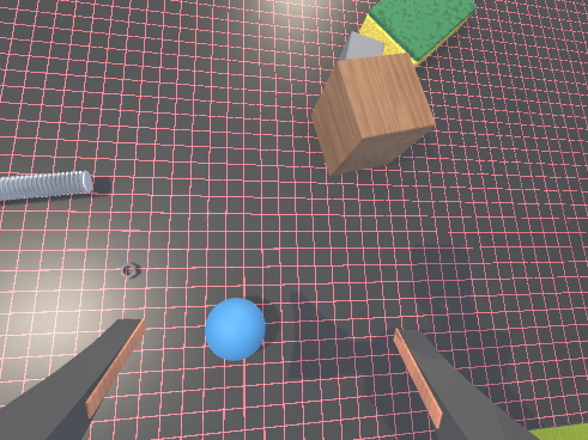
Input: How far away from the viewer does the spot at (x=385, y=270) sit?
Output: approximately 27.6 centimetres
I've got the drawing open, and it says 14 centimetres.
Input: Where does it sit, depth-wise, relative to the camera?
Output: 14 centimetres
